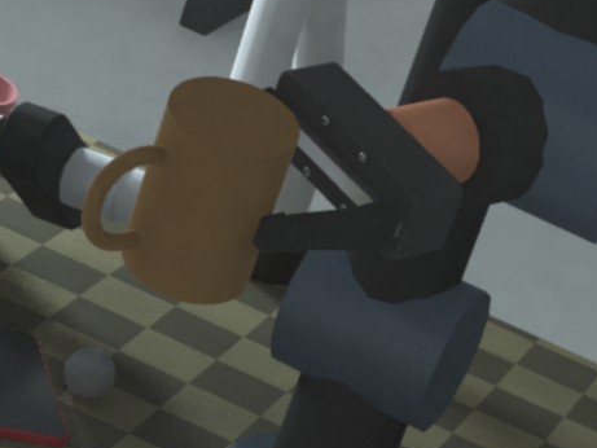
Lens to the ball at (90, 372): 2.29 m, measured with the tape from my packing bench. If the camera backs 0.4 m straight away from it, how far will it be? 2.69 m
